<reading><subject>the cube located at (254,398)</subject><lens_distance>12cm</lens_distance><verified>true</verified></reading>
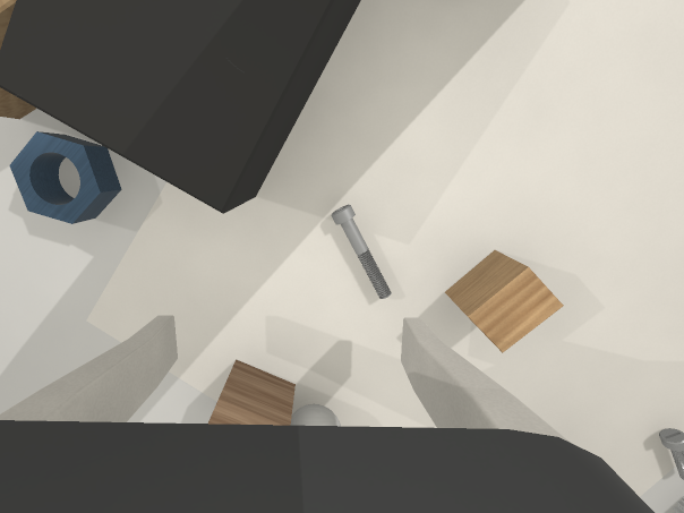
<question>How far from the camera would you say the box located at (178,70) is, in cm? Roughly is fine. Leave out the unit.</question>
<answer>7</answer>
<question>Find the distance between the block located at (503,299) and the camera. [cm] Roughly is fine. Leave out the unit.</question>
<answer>11</answer>
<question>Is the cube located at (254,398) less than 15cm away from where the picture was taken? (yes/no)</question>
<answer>yes</answer>
